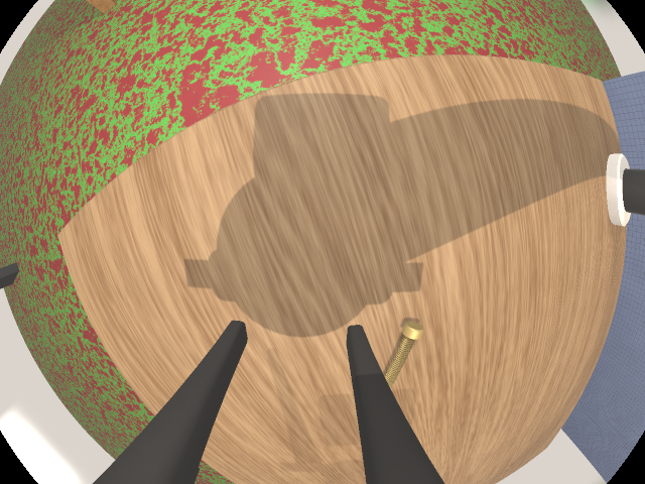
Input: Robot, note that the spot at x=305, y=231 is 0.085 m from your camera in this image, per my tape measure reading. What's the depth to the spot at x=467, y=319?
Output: 0.094 m
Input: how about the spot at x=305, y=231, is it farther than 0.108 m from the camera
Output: No
